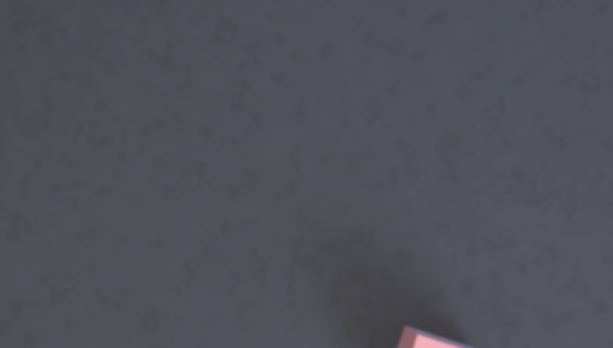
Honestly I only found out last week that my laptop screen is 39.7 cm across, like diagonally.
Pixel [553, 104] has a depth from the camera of 28.6 cm.
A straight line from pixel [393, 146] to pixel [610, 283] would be 10.3 cm long.
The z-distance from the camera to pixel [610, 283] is 28 cm.
